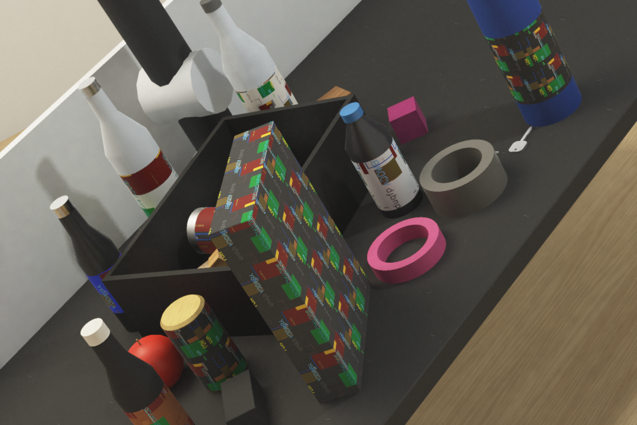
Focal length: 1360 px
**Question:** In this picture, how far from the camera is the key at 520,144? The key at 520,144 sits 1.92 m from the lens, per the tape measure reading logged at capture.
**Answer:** 1.92 m

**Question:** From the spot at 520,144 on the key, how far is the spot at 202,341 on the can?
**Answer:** 0.53 m

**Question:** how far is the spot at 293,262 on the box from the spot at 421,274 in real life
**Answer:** 0.26 m

